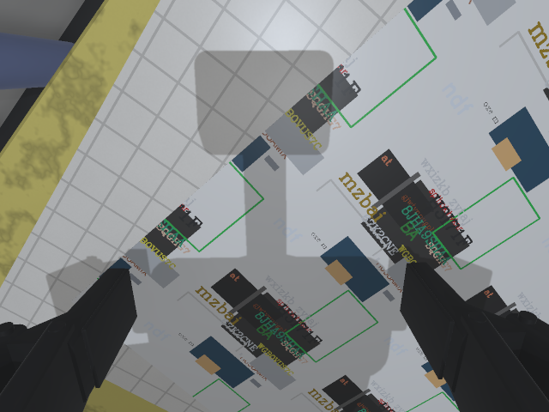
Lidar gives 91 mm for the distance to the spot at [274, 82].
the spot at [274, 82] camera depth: 91 mm.
